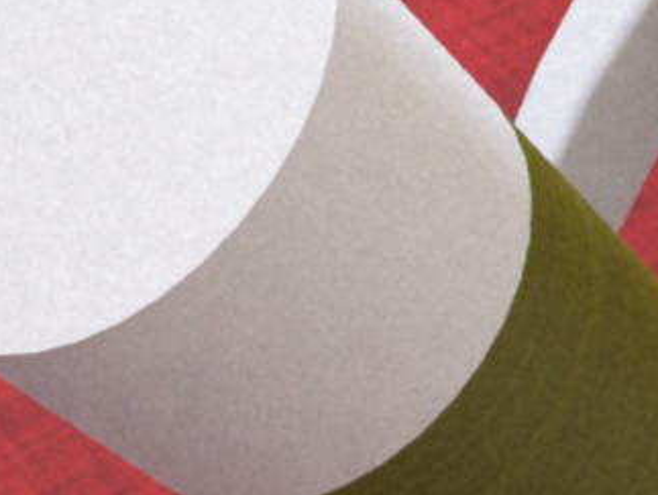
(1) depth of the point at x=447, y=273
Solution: 0.22 m.
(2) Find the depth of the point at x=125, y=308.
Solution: 0.202 m.
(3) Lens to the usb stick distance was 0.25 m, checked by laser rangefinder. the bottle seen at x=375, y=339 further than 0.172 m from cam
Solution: Yep.
